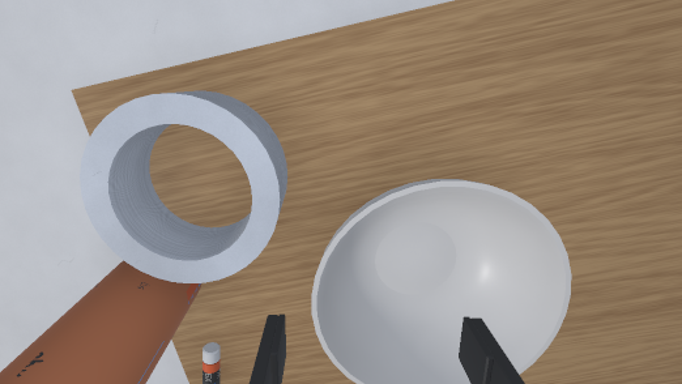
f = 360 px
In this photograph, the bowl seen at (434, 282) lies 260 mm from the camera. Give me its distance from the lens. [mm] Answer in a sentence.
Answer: The camera is 260 mm from the bowl seen at (434, 282).
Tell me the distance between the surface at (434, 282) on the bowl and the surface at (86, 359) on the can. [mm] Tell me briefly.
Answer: 208 mm
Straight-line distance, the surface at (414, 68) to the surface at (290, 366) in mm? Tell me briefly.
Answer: Straight line: 235 mm.
